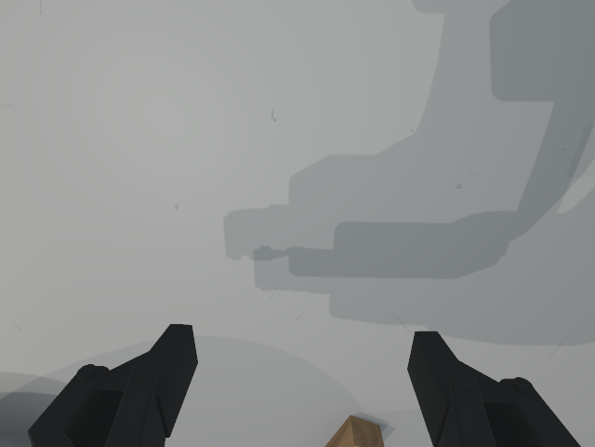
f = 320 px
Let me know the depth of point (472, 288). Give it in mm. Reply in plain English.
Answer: I'd estimate 169 mm.
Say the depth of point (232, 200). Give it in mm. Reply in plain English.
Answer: Its depth is about 151 mm.
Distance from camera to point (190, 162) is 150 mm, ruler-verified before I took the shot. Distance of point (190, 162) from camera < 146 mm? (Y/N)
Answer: N
